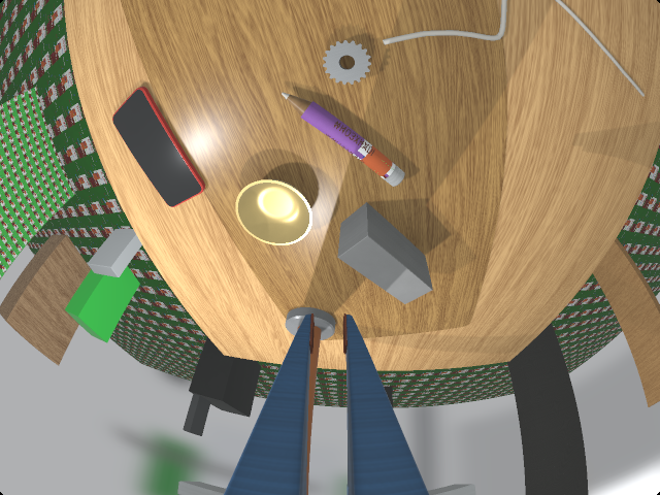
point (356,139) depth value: 21cm.
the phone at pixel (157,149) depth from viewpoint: 23cm.
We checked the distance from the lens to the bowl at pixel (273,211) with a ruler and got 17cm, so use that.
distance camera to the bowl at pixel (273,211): 17cm.
